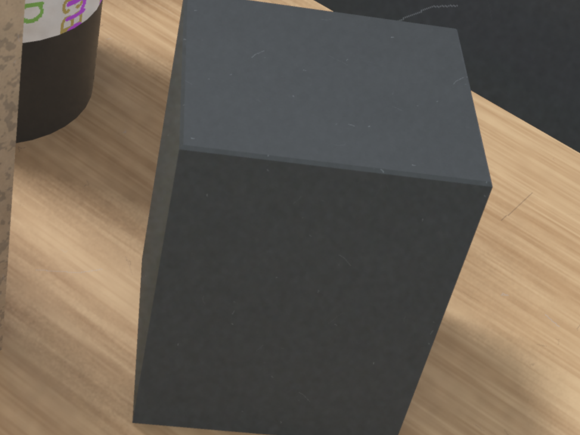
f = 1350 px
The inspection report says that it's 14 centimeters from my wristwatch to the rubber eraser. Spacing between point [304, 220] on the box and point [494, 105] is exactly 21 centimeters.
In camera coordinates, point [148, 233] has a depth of 39 centimeters.
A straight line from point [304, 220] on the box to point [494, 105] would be 21 centimeters long.
